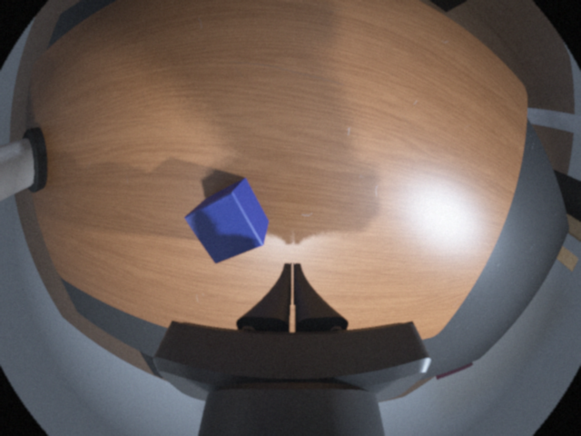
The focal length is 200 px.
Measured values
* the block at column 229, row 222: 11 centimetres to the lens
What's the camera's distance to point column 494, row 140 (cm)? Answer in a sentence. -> The depth is 11.7 centimetres.
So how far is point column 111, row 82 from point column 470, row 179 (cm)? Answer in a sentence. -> I get 33.8 centimetres.
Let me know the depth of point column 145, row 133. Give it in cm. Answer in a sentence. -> The depth is 12 centimetres.
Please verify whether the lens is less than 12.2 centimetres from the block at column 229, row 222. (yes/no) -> yes
